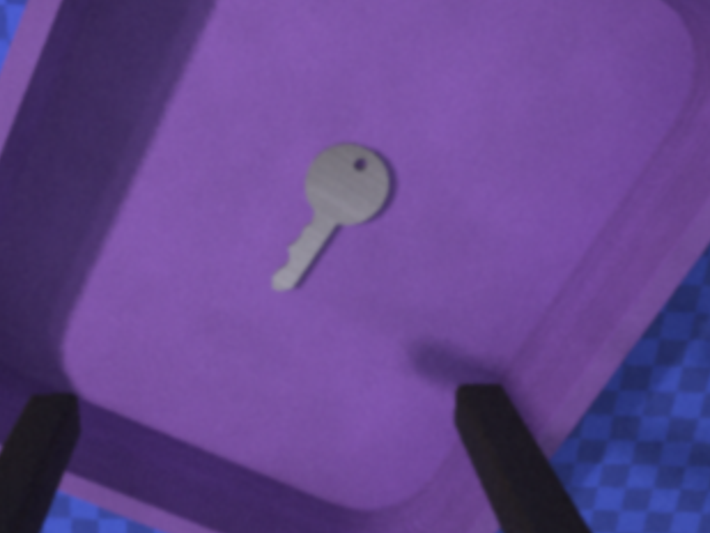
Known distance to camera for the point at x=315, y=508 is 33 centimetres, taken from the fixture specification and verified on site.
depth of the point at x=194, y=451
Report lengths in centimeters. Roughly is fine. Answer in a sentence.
Seen from the camera, the point at x=194, y=451 lies at a depth of 32 centimetres.
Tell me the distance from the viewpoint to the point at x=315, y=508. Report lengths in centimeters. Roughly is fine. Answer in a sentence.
The camera is separated from the point at x=315, y=508 by 33 centimetres.
